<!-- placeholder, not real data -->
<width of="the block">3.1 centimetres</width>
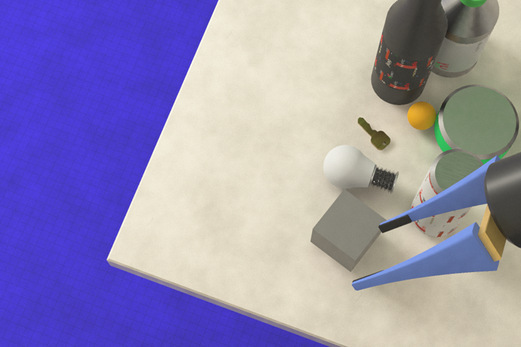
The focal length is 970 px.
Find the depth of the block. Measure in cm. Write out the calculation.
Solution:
Physical size ≈ 5.5 cm
Endpoints: (325, 213), (369, 246)
Size in pixels = √((369 - 325)² + (246 - 213)²) = 55 px
Depth = focal length · physical size / size in pixels = 970 · 5.5 / 55 = 97.0 cm
